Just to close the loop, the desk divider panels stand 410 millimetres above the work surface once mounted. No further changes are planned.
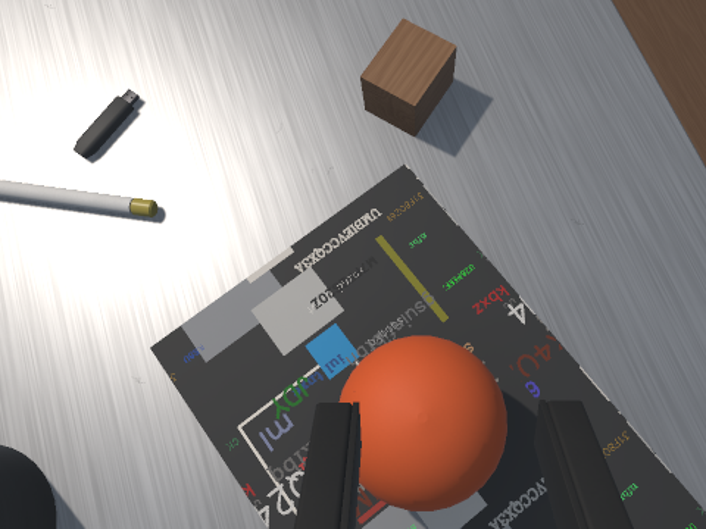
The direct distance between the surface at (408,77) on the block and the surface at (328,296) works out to 117 millimetres.
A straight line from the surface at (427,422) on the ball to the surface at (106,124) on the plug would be 247 millimetres long.
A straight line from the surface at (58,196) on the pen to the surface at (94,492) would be 152 millimetres long.
